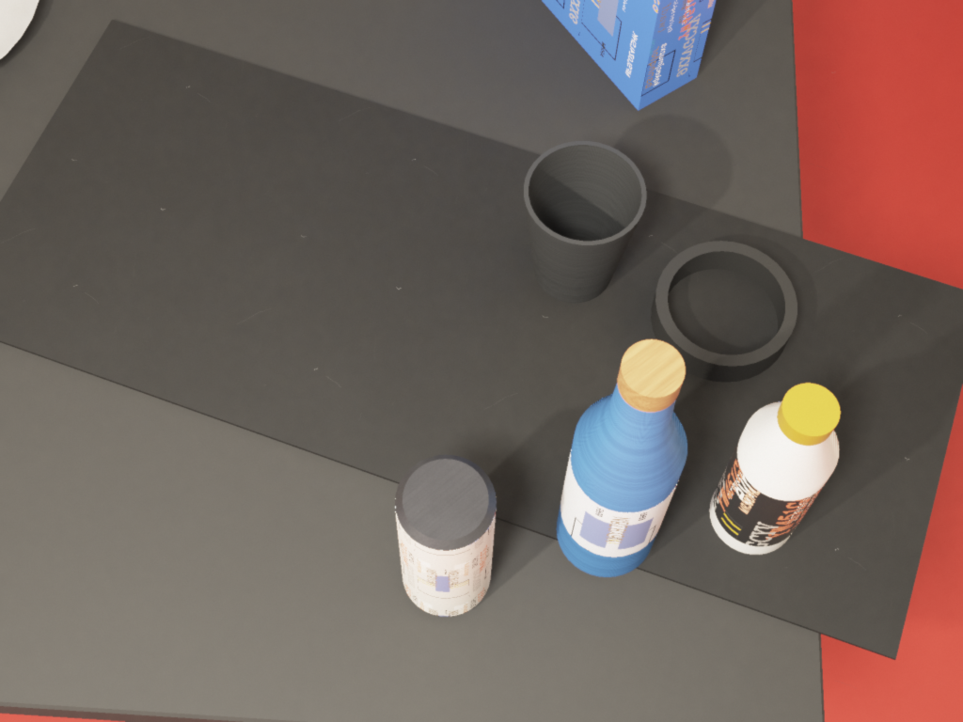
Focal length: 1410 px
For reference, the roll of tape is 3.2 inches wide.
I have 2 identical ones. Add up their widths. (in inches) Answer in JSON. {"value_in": 6.4}
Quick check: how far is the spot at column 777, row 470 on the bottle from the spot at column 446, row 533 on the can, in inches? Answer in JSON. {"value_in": 6.4}
